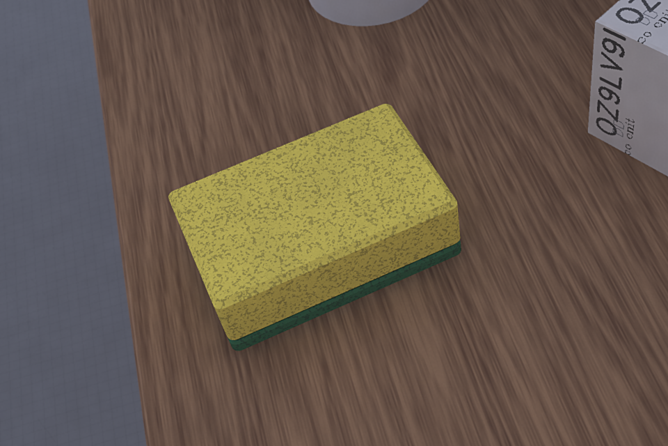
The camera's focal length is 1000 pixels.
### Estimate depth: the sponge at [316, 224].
33 cm

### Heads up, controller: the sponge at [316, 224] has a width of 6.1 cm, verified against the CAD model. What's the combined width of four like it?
24.4 cm

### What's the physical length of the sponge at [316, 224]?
8.6 cm

